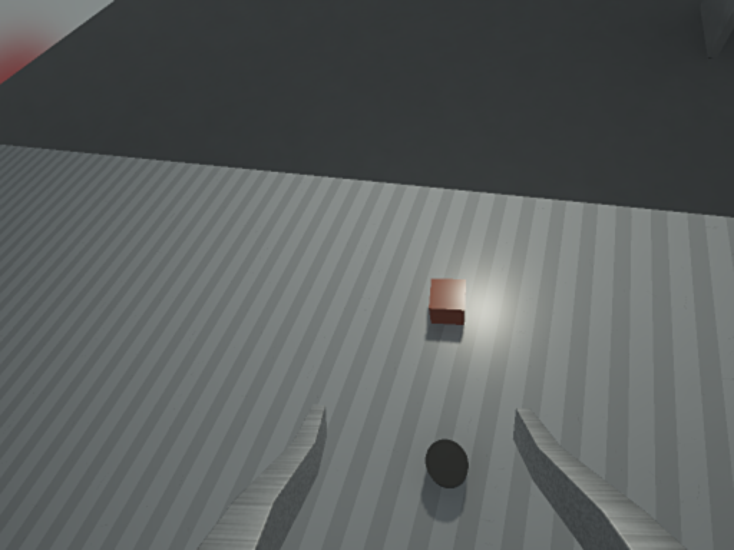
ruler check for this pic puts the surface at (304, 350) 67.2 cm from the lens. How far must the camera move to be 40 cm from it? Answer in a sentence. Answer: It works out to 27.2 cm.
